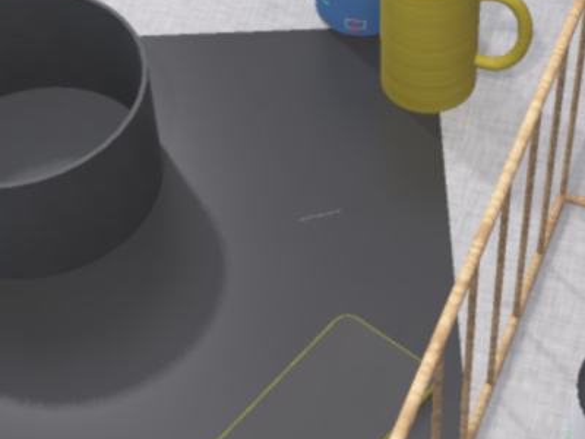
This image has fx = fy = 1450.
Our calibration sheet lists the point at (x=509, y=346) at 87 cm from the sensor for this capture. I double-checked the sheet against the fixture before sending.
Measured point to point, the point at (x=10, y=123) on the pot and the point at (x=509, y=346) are 37.8 cm apart.
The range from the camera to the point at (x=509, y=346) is 87 cm.
